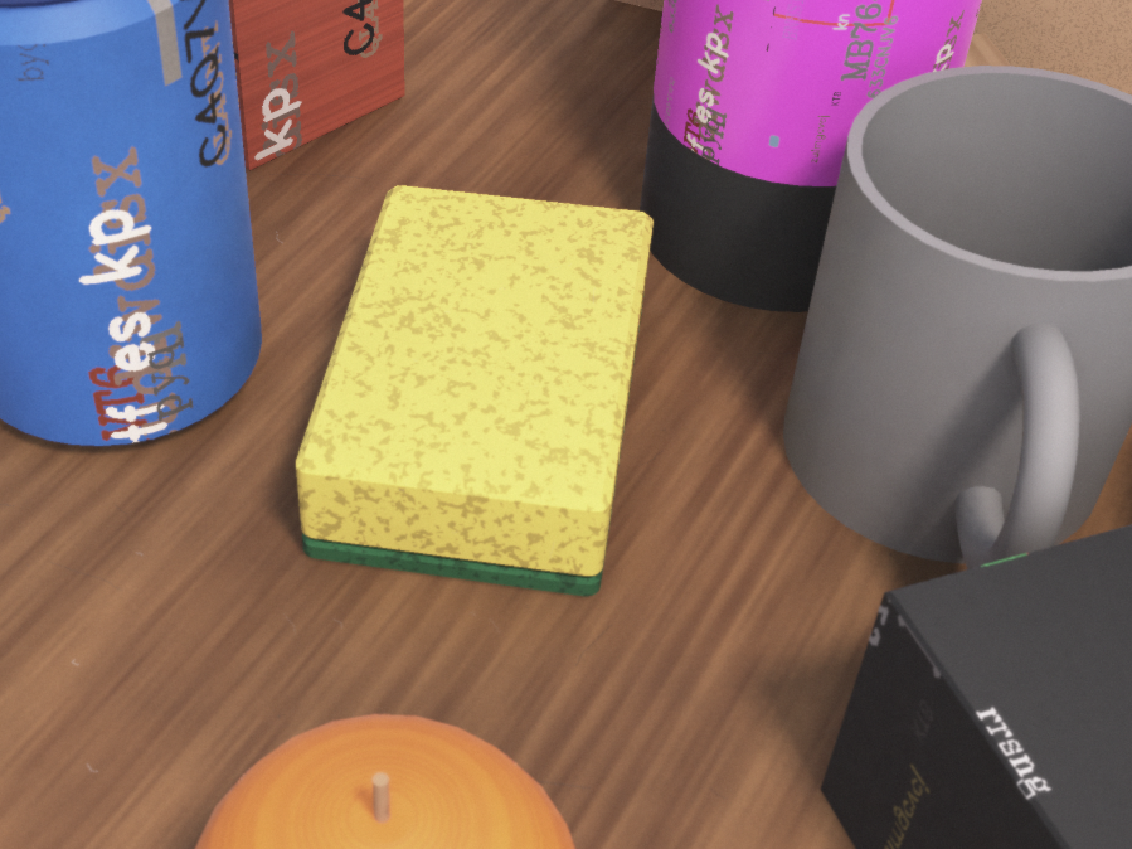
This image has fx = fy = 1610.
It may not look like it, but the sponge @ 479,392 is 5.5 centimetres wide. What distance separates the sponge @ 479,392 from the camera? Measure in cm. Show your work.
Actual span = 5.5 cm (your figure)
Edges: (329, 364), (625, 405)
Apparent span = √((625 − 329)² + (405 − 364)²) = 299 px
Depth = focal length × actual span ÷ apparent span = 1610 × 5.5 ÷ 299 = 29.6 cm
